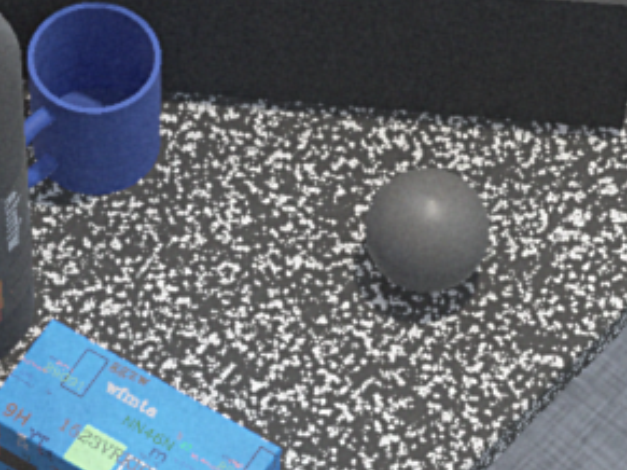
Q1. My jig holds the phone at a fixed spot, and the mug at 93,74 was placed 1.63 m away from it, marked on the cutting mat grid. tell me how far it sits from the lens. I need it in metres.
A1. 1.63 m

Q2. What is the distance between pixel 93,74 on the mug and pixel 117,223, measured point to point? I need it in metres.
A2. 0.07 m

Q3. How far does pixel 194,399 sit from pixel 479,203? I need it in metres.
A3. 0.17 m

